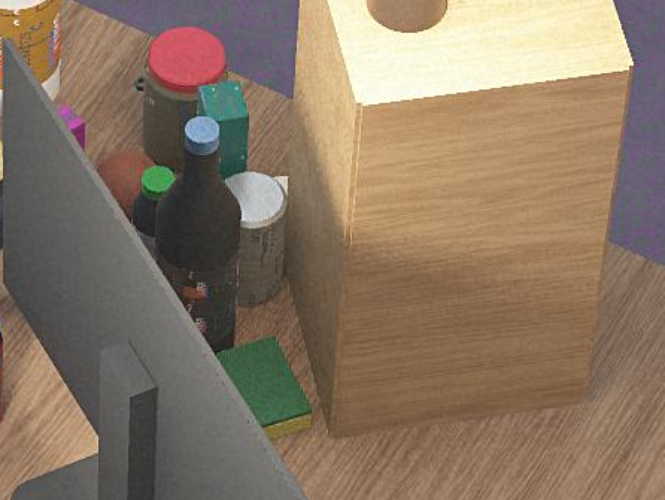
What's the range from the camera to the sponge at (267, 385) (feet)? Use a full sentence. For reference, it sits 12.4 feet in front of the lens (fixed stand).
The sponge at (267, 385) is at a depth of 12.4 feet.
